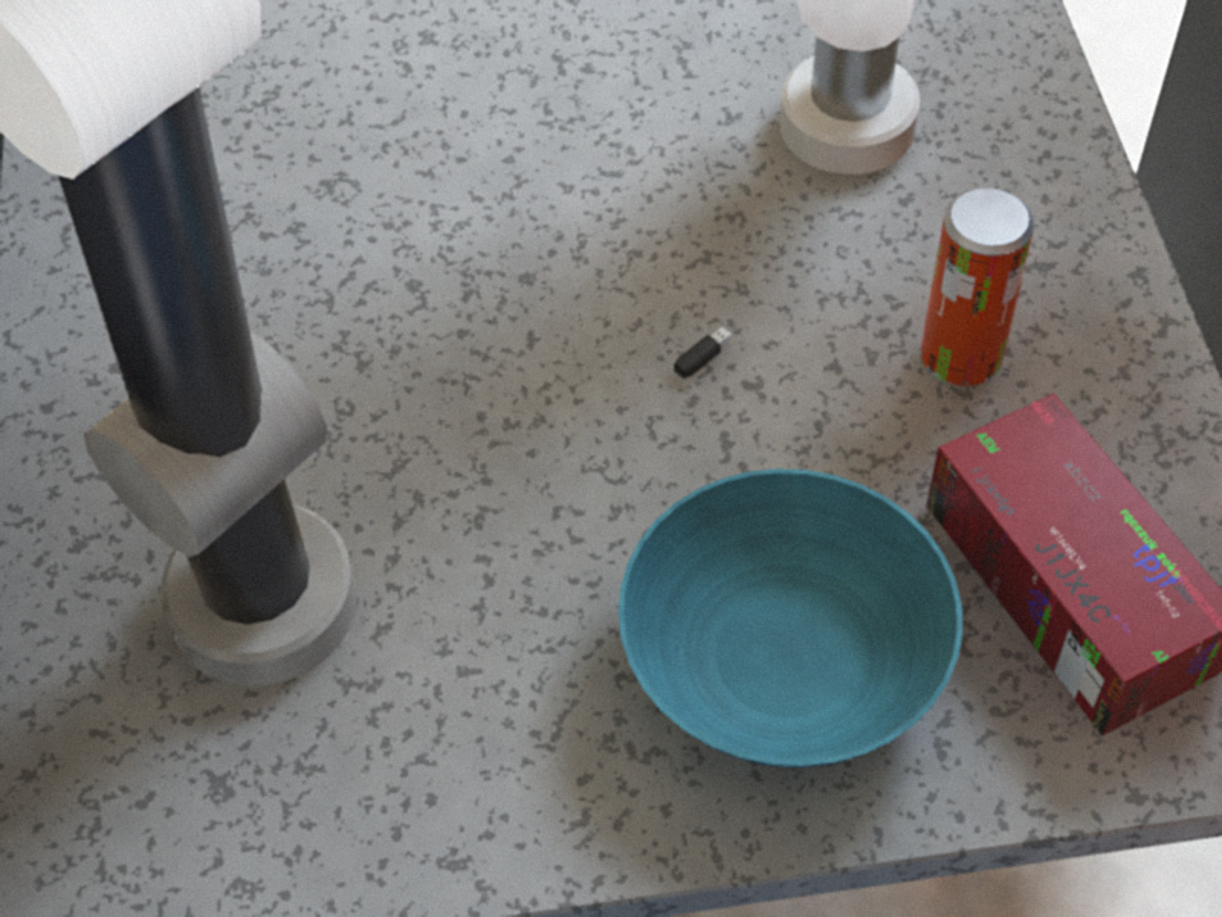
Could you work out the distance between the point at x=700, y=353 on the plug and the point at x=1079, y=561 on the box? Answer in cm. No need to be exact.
approximately 29 centimetres

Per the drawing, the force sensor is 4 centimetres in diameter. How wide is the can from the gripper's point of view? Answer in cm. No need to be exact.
approximately 5 centimetres

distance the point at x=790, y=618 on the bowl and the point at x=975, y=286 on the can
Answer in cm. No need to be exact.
approximately 23 centimetres

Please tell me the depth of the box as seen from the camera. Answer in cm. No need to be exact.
approximately 104 centimetres

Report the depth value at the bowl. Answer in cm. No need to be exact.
approximately 109 centimetres

